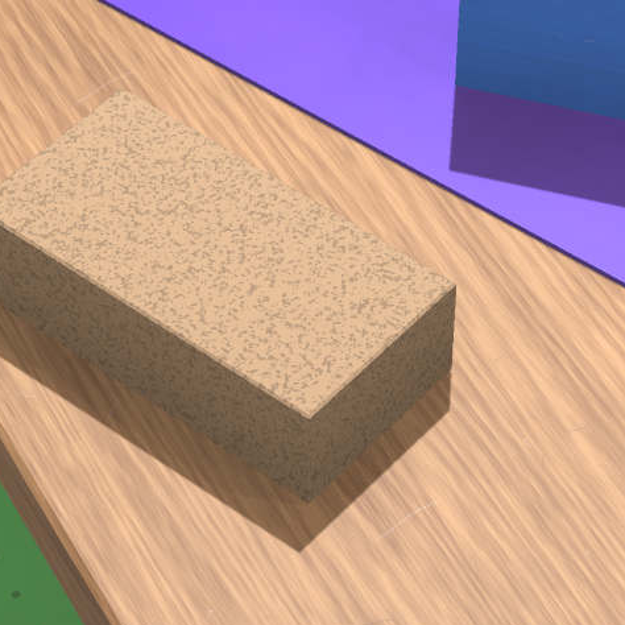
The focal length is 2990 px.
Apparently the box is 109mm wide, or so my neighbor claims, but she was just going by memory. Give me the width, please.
73mm
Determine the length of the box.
131mm
